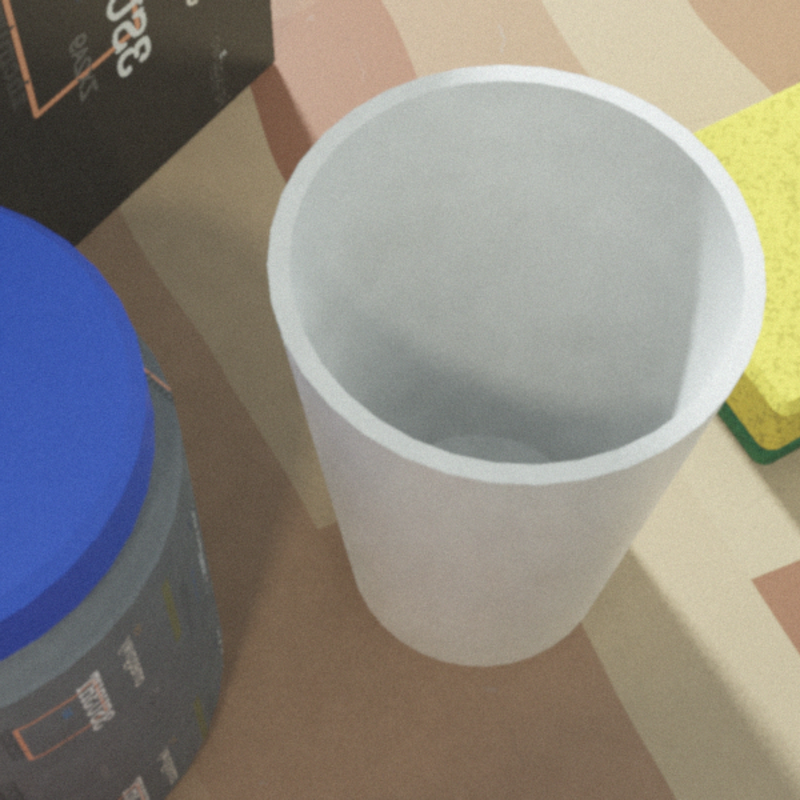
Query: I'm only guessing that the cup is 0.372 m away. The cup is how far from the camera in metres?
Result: 0.317 m.
